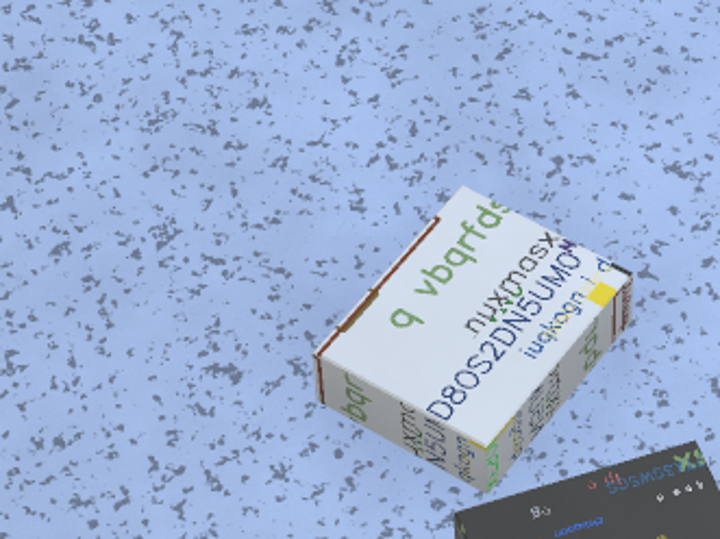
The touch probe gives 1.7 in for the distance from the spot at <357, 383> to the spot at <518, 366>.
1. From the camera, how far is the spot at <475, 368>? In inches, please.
around 35.3 in
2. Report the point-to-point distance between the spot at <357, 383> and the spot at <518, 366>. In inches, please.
1.7 in
